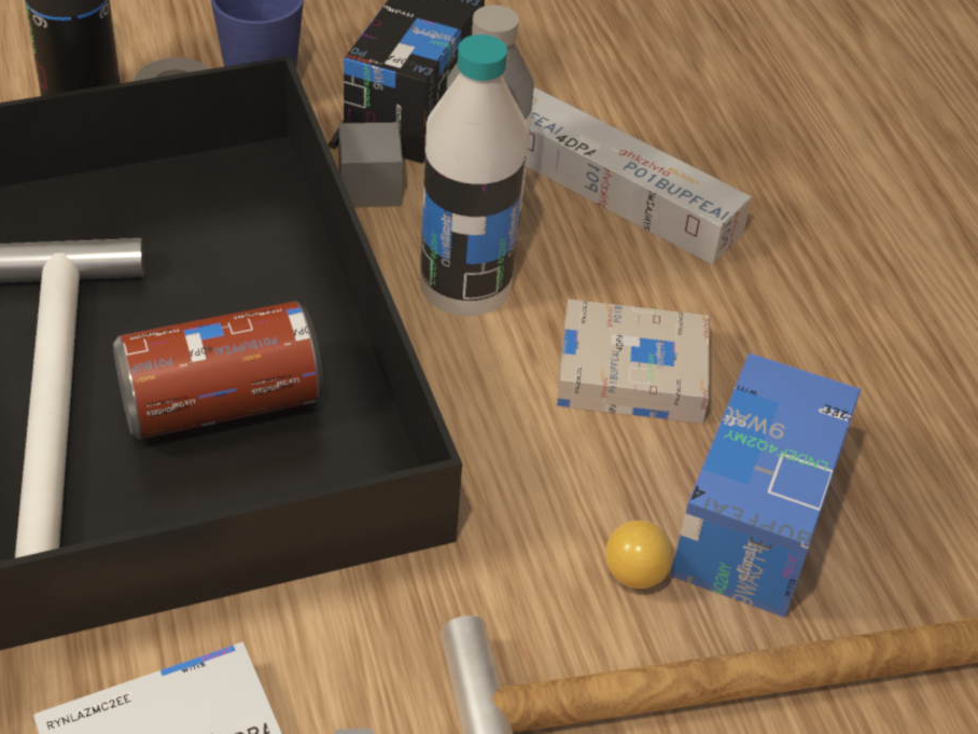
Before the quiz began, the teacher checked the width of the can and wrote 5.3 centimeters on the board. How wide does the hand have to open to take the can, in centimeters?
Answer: 5.3 centimeters
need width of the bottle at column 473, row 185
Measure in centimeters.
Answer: 5.2 centimeters
